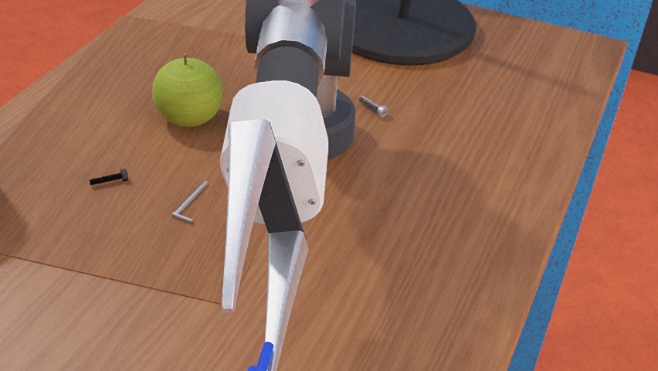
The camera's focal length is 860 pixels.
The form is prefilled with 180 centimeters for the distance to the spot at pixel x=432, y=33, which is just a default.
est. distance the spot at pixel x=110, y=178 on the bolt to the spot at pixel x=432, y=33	39 centimeters
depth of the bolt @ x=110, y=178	74 centimeters
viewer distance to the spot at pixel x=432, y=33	94 centimeters
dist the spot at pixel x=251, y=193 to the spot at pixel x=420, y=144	37 centimeters
